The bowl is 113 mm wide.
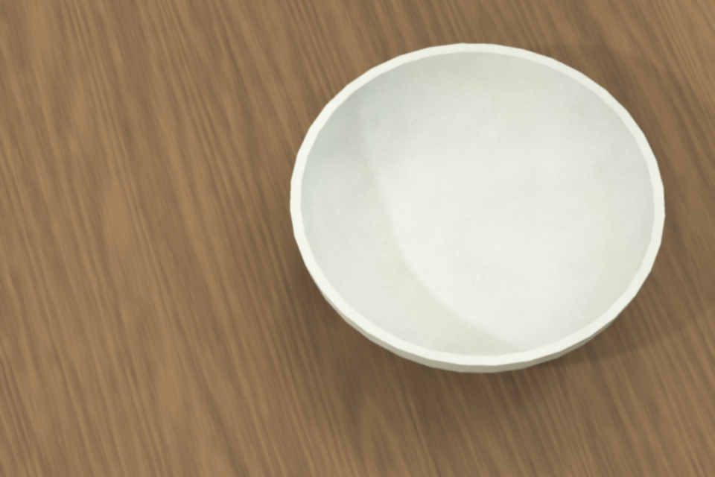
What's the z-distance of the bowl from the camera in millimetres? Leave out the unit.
772
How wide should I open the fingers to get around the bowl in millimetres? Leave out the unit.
113
